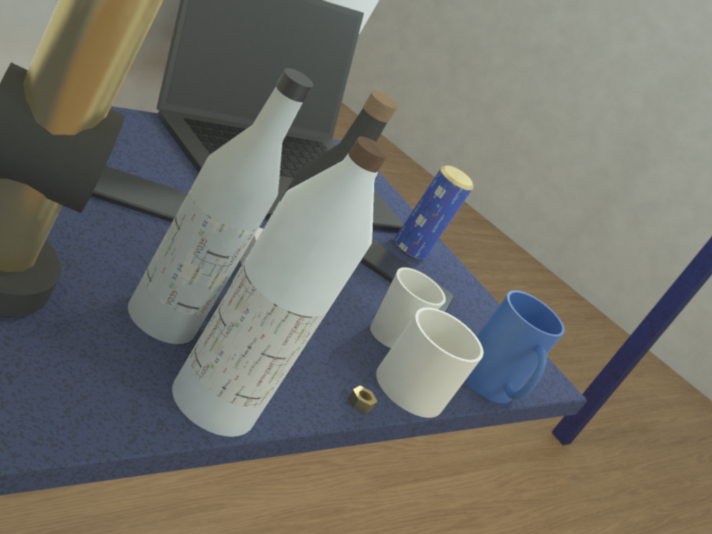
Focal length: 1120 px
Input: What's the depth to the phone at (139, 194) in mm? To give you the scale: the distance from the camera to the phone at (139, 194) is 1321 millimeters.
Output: 1321
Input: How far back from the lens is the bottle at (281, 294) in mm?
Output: 982
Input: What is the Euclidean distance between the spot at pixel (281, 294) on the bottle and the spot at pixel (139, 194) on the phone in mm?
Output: 404
